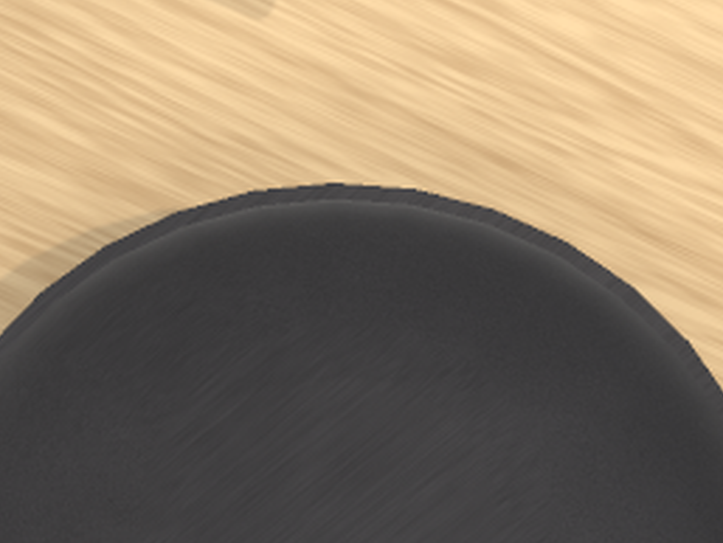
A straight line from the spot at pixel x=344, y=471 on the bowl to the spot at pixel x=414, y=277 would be 5.1 centimetres long.
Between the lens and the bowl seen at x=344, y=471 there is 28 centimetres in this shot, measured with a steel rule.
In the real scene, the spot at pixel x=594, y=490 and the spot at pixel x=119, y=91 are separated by 13.8 centimetres, point to point.
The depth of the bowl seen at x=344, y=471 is 28 centimetres.
